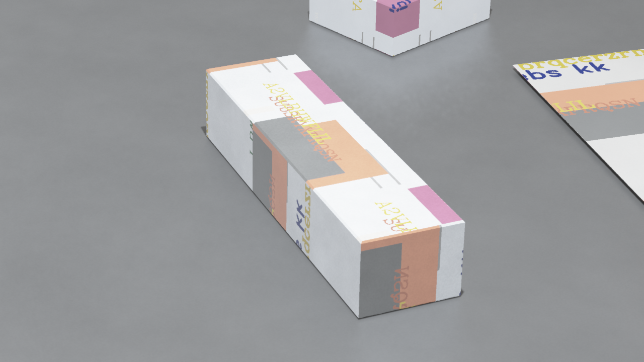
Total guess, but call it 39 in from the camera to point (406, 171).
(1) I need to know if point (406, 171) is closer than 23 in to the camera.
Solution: no
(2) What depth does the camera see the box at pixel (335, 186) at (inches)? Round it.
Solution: 31 in
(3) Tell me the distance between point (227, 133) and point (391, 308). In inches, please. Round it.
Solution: 6 in
